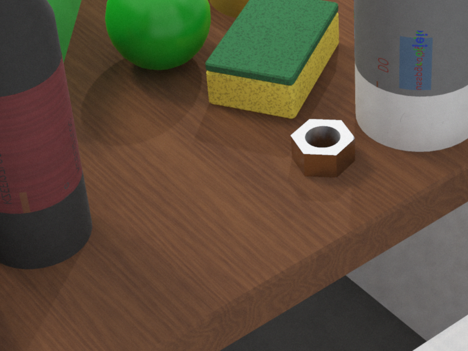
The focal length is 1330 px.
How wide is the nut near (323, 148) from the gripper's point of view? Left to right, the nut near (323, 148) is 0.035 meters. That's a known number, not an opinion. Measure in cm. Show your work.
Physical size: about 3.5 cm, as given
So the width is 3.5 cm.
